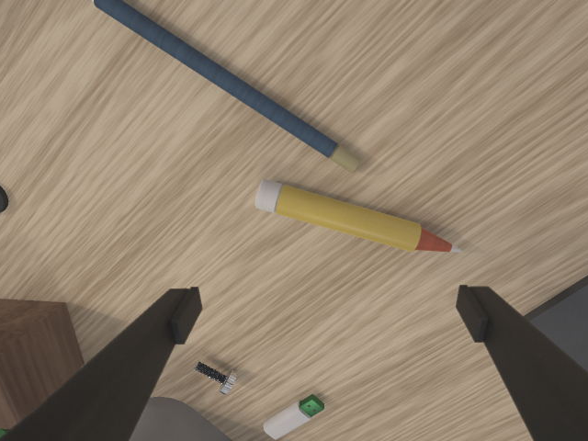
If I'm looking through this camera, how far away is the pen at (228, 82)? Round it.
15 cm
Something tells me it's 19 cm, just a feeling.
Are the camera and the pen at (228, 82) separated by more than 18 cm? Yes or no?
no
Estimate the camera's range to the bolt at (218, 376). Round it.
22 cm
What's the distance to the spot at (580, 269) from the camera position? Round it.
17 cm
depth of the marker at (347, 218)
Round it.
16 cm
